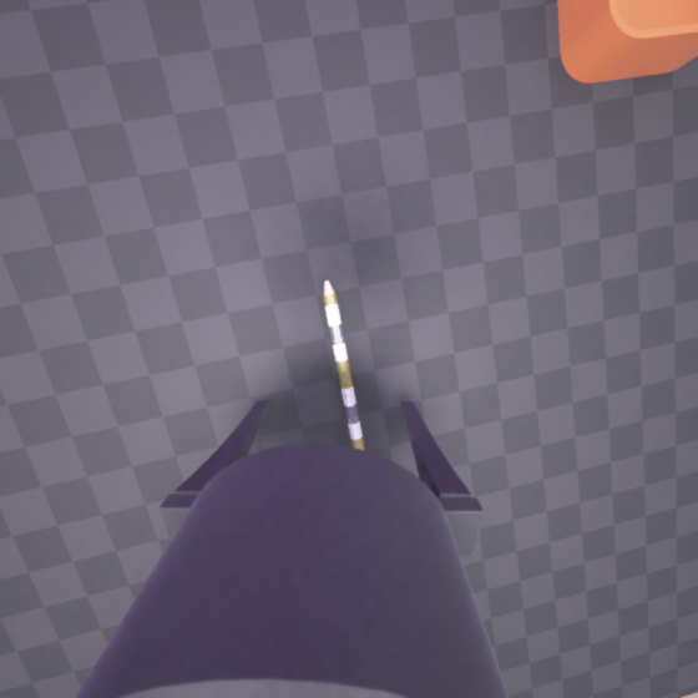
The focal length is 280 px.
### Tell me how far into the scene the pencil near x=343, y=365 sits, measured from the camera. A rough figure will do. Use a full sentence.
Measured from the camera, the pencil near x=343, y=365 is 17 centimeters away.

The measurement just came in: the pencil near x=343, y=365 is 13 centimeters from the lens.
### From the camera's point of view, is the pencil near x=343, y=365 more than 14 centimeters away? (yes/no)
No.

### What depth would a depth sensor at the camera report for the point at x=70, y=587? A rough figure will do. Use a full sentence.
Seen from the camera, the point at x=70, y=587 lies at a depth of 14 centimeters.

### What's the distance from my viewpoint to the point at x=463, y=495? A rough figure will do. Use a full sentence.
The range from the camera to the point at x=463, y=495 is 7 centimeters.

